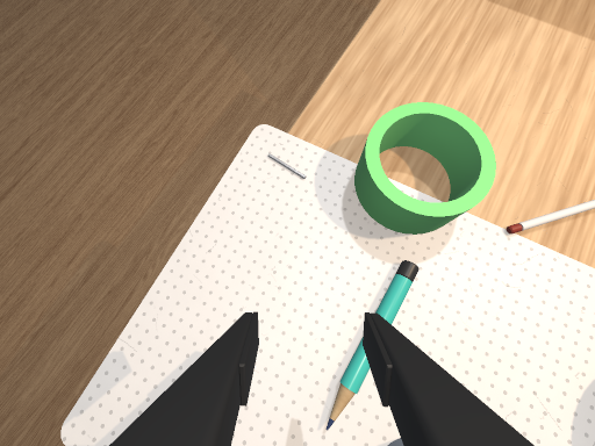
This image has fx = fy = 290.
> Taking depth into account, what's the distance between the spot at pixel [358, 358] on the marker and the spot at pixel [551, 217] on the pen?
20.2 centimeters
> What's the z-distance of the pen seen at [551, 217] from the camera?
24.8 centimeters
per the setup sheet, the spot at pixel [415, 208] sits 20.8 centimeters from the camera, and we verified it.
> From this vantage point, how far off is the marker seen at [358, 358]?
21.2 centimeters
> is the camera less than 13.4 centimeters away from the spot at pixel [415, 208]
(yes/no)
no
